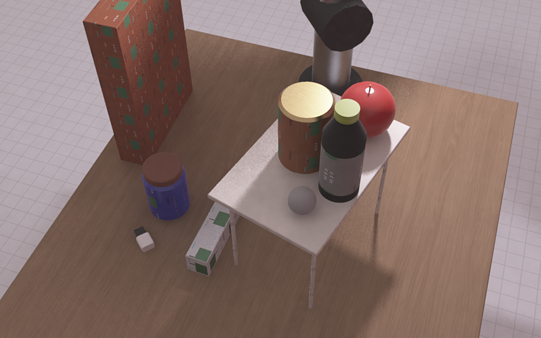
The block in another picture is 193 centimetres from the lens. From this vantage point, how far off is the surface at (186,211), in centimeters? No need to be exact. 111 centimetres, roughly.
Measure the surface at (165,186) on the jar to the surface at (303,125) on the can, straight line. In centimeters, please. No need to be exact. Estimated: 30 centimetres.
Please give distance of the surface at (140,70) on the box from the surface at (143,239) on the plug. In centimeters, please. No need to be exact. I'd say 27 centimetres.
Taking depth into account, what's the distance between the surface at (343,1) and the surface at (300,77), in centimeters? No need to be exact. It's about 22 centimetres.
